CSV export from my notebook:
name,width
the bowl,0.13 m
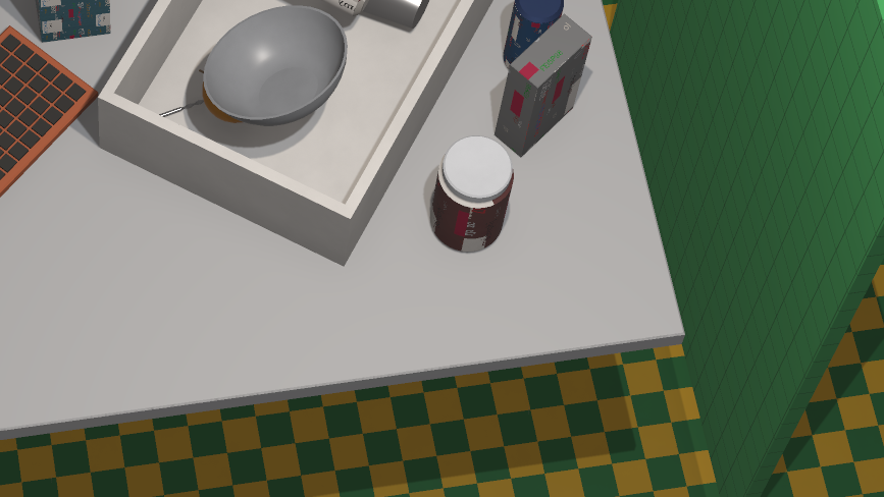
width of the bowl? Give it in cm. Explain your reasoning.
True size ≈ 13.0 cm (from the question)
No estimate is needed, so the answer is 13.0 cm.
